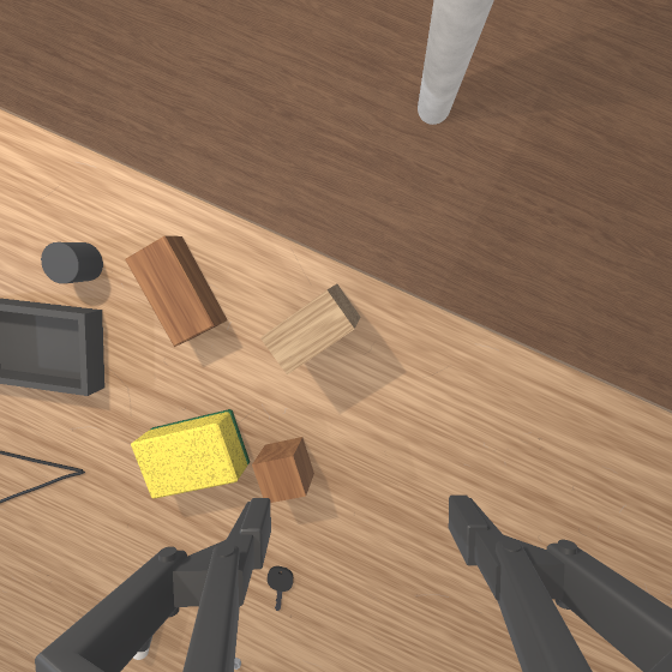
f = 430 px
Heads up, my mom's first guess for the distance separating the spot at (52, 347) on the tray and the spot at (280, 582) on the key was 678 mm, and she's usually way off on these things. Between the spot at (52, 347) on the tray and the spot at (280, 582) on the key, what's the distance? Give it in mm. 326 millimeters
